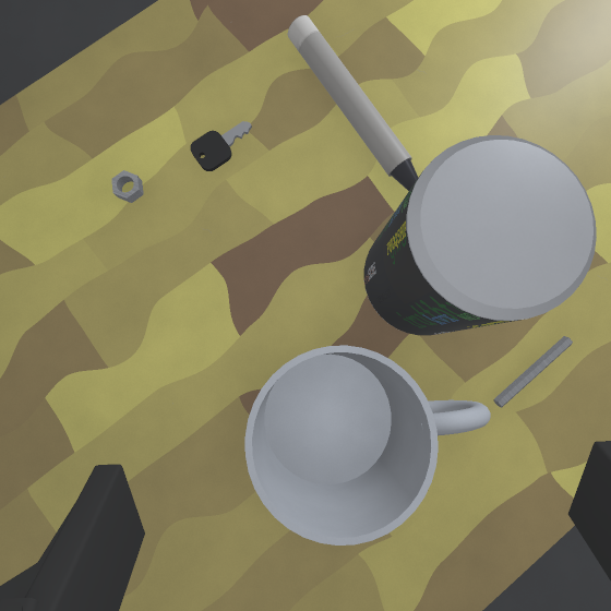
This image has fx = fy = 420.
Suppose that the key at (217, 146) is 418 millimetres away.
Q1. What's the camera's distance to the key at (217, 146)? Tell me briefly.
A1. You said it's 418 millimetres.

